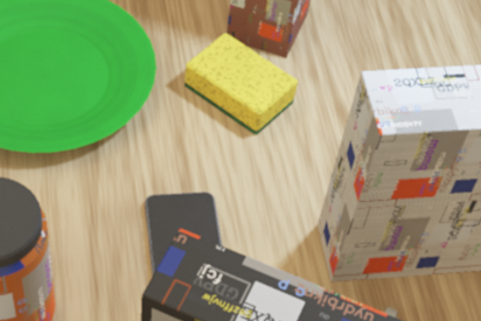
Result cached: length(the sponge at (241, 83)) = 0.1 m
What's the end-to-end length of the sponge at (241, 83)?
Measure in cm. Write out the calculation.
True span = 10.0 cm, as given
So the length is 10.0 cm.
